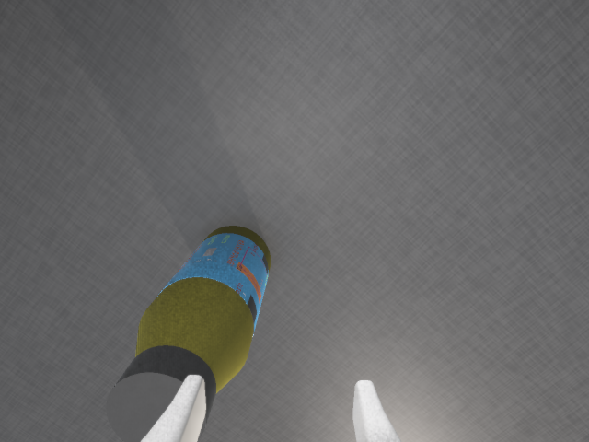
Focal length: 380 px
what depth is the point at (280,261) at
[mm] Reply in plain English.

Around 228 mm.

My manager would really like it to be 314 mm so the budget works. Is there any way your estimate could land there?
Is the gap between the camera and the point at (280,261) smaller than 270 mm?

yes

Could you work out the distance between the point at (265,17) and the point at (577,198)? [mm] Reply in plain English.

Just about 197 mm.

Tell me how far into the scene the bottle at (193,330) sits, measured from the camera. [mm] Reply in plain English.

It's roughly 128 mm from the lens.

